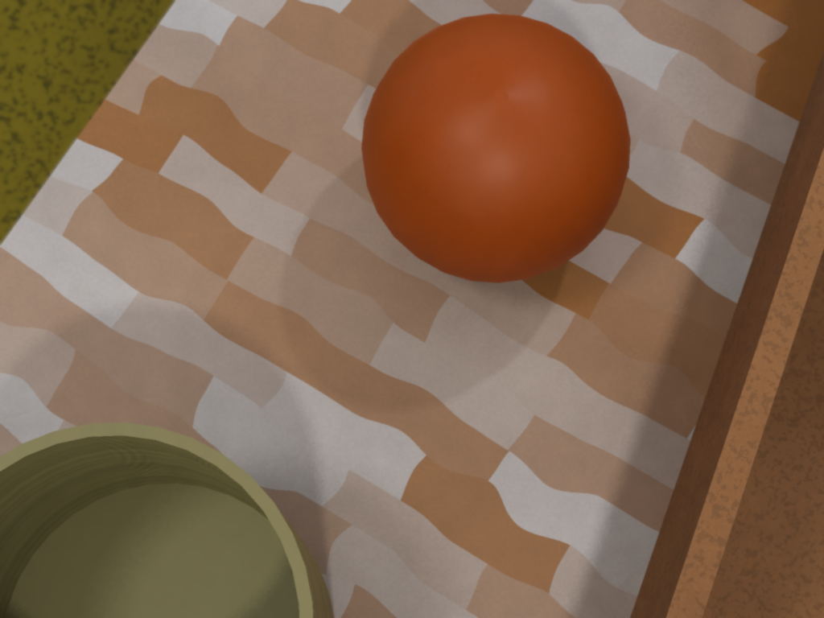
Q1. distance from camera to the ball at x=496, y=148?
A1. 36.7cm

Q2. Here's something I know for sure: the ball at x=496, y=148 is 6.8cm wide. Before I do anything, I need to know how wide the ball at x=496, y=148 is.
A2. 6.8cm

